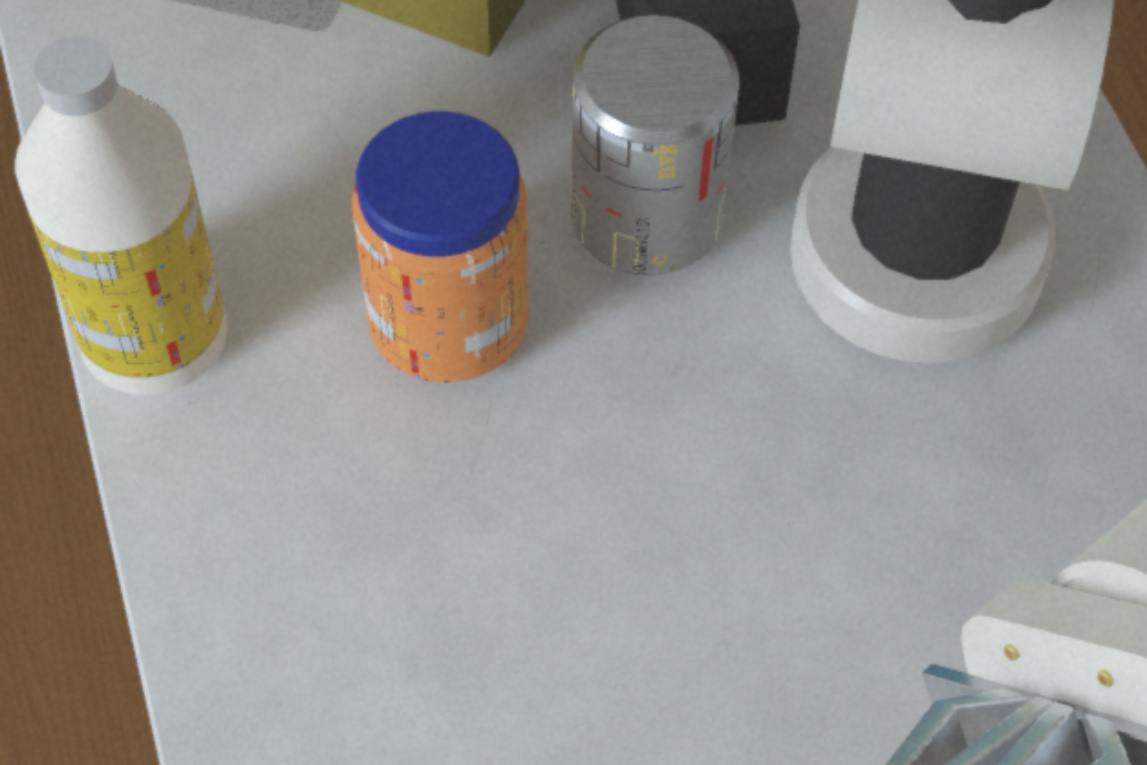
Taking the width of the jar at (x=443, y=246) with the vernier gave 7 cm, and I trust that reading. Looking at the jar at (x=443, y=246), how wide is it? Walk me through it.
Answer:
Real size = 7.0 cm (given)
Answer: 7.0 cm
